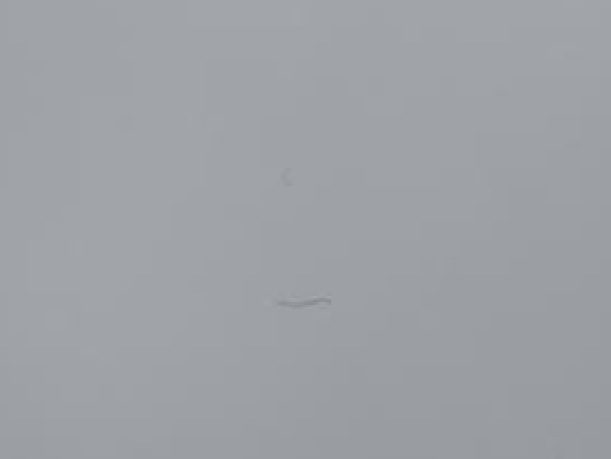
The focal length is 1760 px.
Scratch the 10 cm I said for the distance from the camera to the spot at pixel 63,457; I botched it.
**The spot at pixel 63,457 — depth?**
The spot at pixel 63,457 has a depth from the camera of 23 cm.

